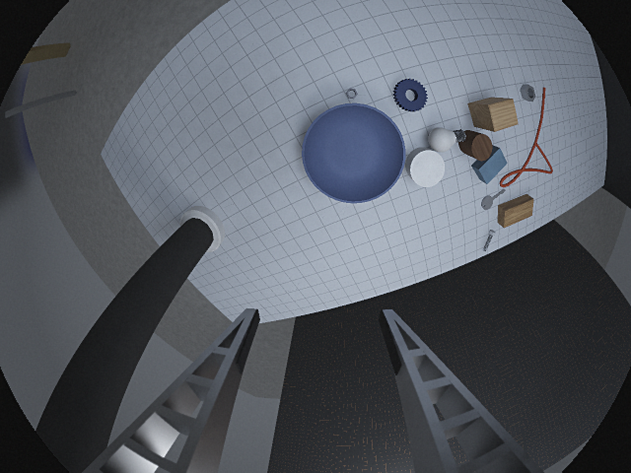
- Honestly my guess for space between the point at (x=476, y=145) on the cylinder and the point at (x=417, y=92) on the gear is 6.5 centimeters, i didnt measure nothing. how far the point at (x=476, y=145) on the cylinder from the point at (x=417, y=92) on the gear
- 10.3 centimeters.
